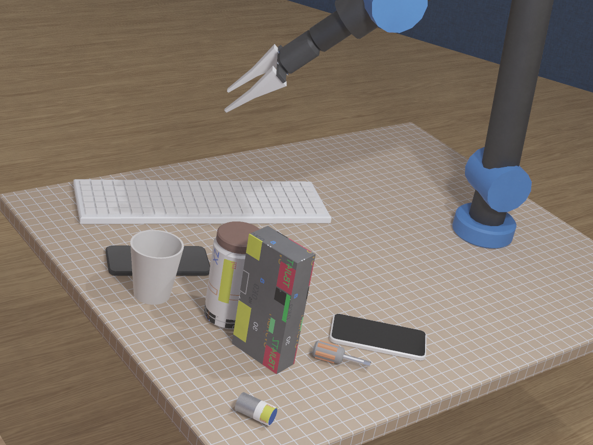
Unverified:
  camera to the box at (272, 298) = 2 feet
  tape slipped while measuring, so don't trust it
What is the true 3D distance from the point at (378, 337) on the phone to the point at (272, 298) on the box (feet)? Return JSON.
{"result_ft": 0.7}

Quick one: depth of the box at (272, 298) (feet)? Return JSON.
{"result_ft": 4.6}

